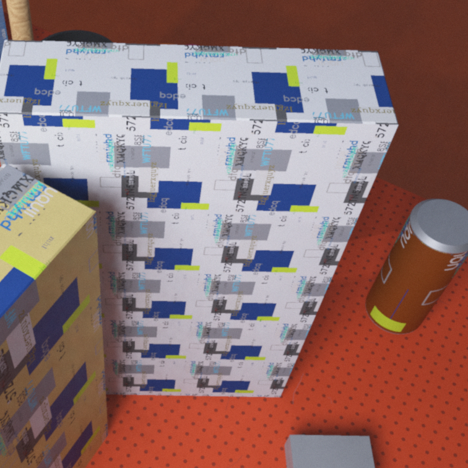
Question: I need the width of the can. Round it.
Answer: 2 inches.

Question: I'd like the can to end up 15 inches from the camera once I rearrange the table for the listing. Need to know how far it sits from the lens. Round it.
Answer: 22 inches.

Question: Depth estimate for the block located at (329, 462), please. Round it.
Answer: 21 inches.

